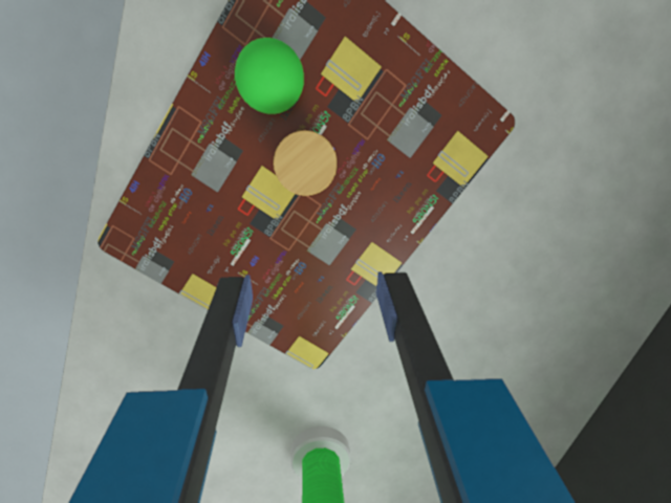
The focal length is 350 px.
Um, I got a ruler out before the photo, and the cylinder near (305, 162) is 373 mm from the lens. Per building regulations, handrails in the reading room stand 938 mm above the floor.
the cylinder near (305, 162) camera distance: 373 mm
